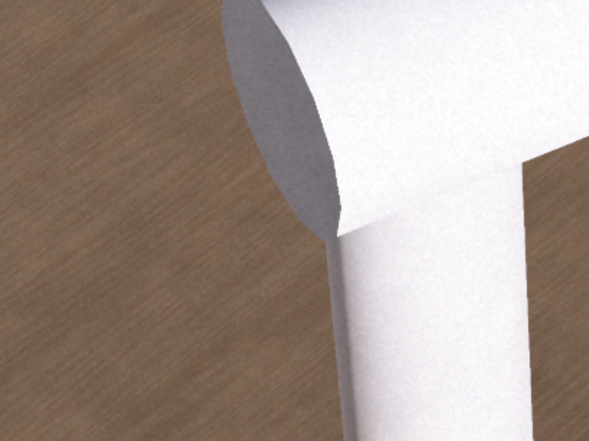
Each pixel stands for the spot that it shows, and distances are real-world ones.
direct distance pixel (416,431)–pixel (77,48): 1.48m
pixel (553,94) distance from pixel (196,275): 1.43m
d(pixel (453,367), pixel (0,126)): 1.46m
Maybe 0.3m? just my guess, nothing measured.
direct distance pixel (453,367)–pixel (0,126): 1.46m
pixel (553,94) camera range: 0.96m
